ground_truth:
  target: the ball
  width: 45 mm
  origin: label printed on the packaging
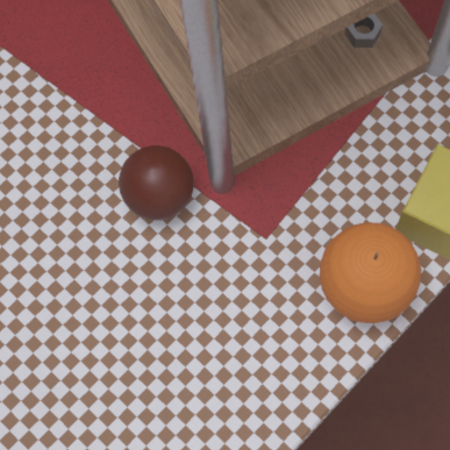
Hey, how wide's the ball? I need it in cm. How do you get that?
Real size ≈ 4.5 cm (from the question)
There's nothing to calculate: the width is 4.5 cm.
